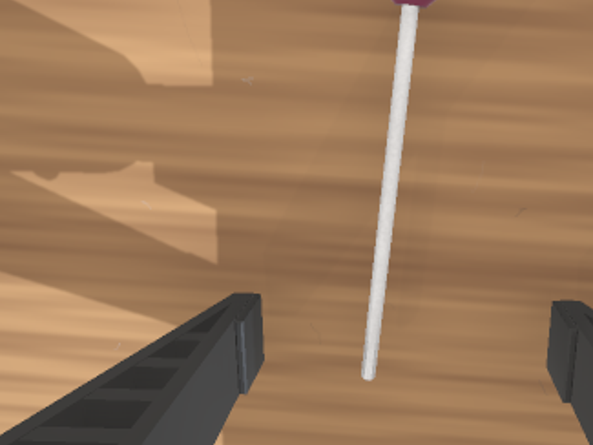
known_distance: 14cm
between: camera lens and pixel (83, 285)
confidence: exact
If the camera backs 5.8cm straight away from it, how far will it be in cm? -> 19.8
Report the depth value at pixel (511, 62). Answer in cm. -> 10.6
